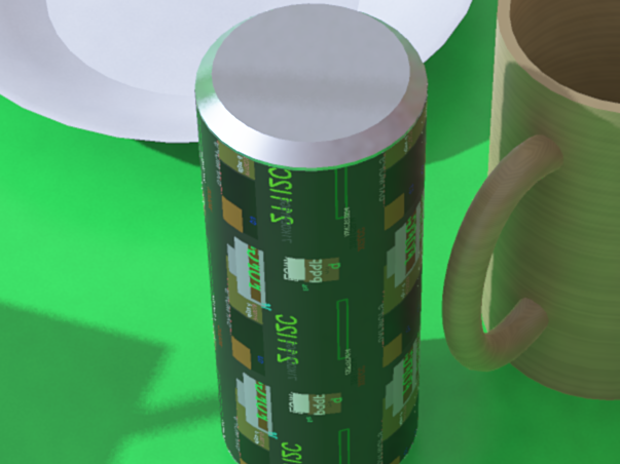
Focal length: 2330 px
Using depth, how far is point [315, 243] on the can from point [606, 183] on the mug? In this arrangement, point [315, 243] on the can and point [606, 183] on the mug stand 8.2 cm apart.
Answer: Straight line: 8.2 cm.
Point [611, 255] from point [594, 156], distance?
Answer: Straight line: 3.5 cm.
